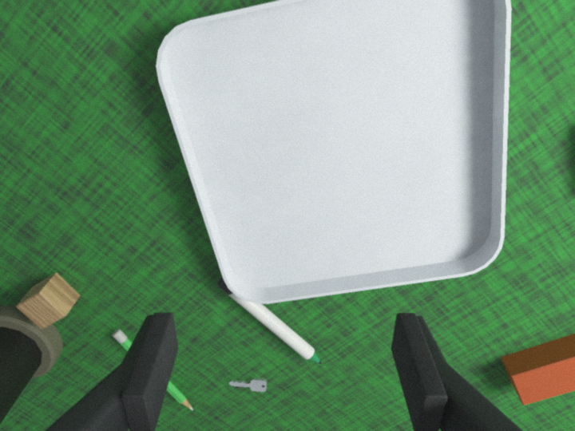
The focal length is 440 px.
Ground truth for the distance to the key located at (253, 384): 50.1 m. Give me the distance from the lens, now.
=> Roughly 50.1 cm. The 50.1 m figure must have the wrong number or unit.
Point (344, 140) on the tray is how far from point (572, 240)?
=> 23.5 cm
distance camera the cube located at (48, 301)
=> 41.5 cm
